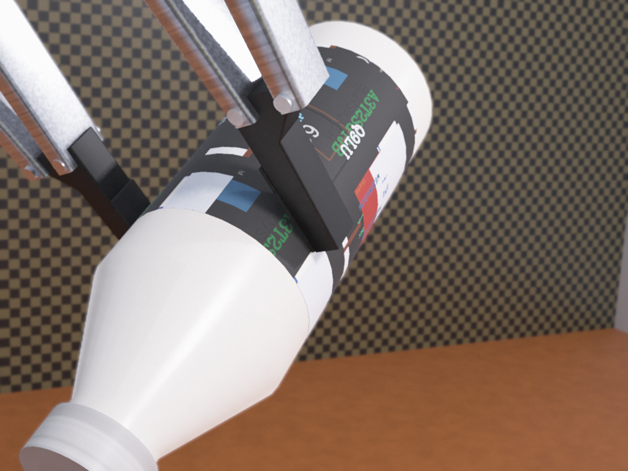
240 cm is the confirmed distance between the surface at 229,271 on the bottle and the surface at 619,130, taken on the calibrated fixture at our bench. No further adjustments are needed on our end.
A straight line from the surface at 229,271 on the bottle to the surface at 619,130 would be 240 cm long.
